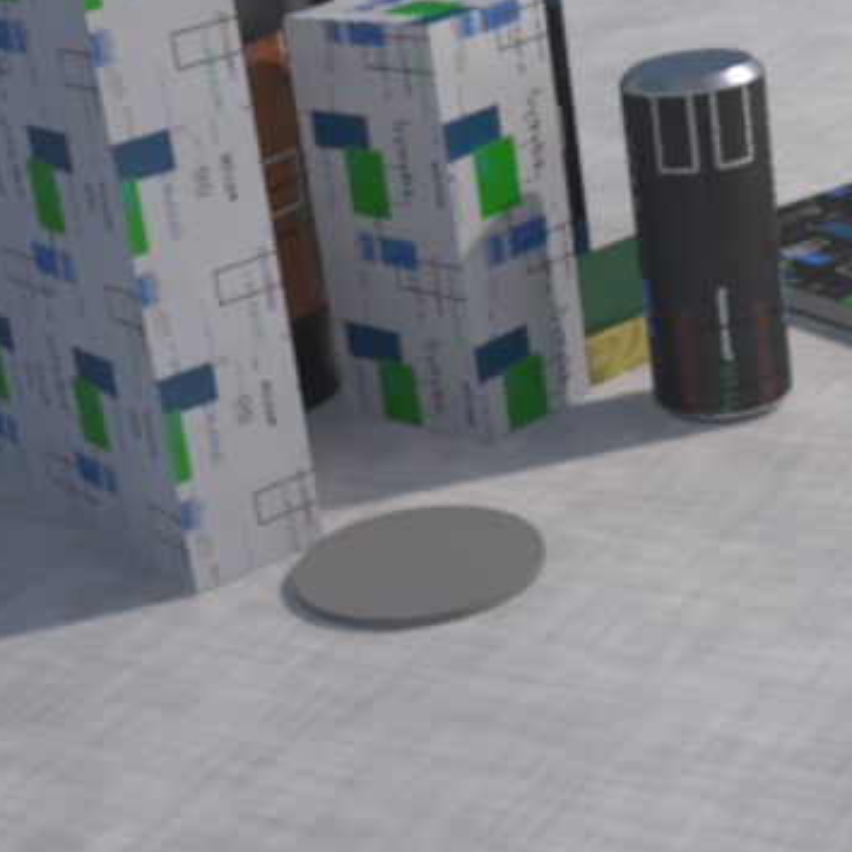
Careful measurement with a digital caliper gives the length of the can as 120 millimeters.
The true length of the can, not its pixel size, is 120 millimeters.
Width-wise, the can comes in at 45 millimeters.
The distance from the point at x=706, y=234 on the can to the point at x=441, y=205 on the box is 85 millimeters.
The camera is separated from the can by 680 millimeters.
